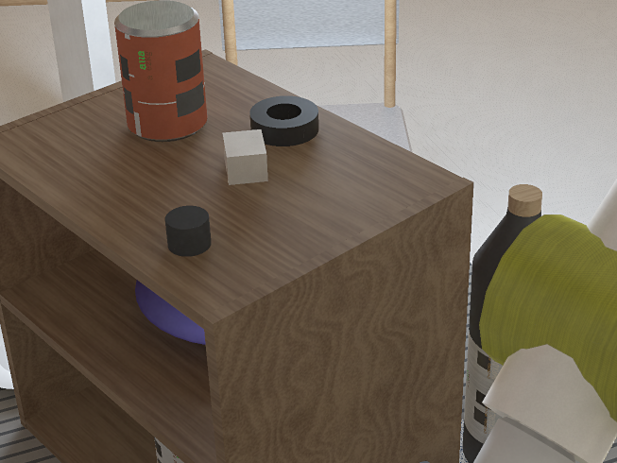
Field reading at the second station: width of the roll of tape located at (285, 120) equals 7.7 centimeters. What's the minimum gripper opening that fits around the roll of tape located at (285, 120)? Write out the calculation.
Physical span ≈ 7.7 cm (from the question)
No estimate is needed, so the answer is 7.7 cm.
